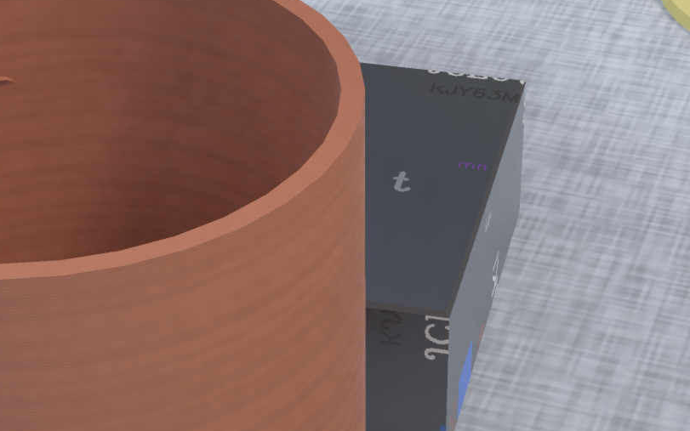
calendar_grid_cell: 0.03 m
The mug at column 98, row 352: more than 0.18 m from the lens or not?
yes
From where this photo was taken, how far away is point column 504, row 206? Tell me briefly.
Somewhere near 0.39 m.
